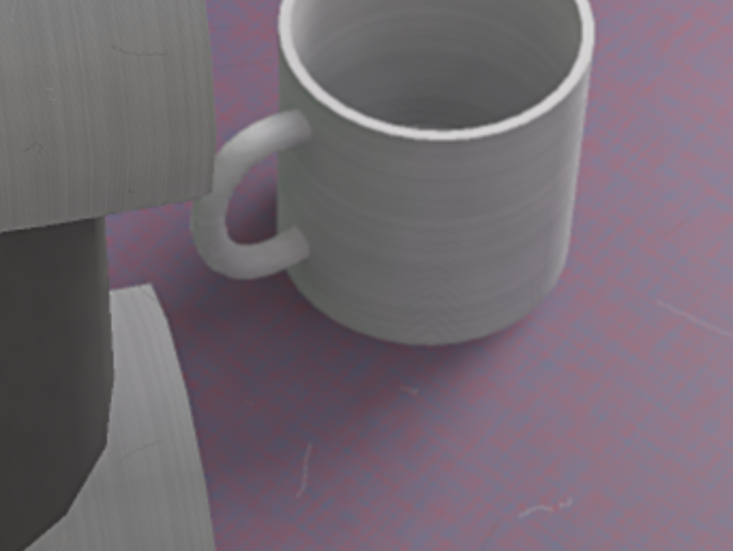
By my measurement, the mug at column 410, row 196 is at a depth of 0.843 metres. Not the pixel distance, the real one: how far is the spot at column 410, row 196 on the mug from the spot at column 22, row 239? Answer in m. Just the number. 0.342
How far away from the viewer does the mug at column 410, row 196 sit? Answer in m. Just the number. 0.843
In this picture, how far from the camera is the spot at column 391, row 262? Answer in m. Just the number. 0.866
